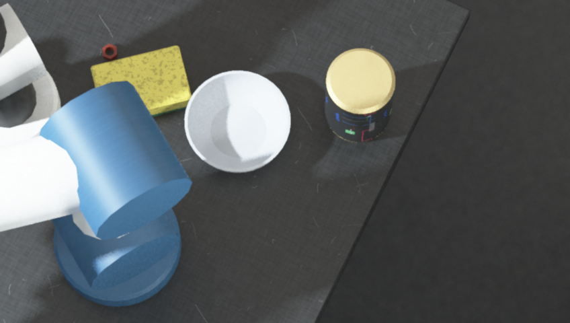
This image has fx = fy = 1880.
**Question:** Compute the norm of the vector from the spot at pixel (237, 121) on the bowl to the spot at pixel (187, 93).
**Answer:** ~0.07 meters

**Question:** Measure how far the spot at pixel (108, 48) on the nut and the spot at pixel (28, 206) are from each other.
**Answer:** ~0.4 meters

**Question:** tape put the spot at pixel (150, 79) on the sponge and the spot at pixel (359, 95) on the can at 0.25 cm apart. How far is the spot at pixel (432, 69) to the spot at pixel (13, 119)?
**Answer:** ~0.47 meters

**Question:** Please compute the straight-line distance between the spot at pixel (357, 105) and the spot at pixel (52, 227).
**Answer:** ~0.37 meters

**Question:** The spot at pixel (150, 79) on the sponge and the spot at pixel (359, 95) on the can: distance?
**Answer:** It looks closer to 0.25 meters, so I'd double-check that 0.25 cm.

